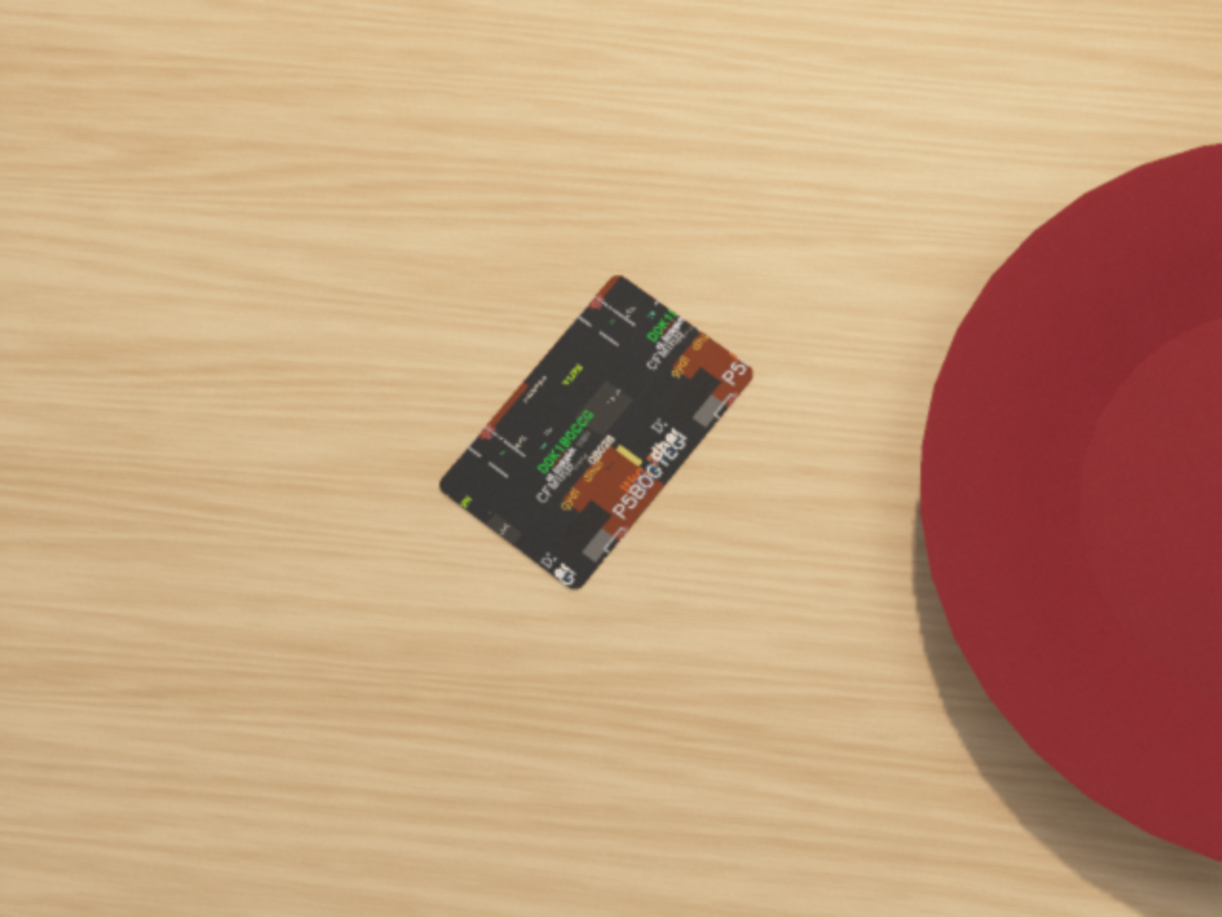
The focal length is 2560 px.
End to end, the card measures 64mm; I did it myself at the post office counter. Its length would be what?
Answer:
64mm
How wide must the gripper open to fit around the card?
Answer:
roughly 40mm
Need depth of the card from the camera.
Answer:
roughly 567mm
